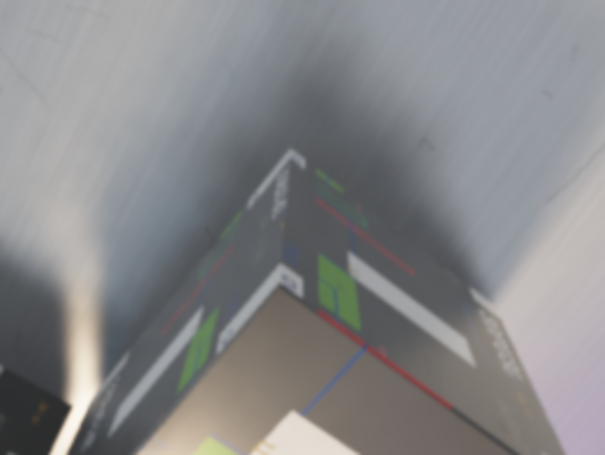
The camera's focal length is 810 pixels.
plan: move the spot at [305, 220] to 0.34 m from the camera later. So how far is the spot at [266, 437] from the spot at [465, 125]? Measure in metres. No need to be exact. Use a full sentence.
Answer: The vector from the spot at [266, 437] to the spot at [465, 125] has a length of 0.12 m.
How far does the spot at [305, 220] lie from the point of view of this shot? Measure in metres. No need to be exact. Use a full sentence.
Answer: The camera depth at the spot at [305, 220] is 0.19 m.
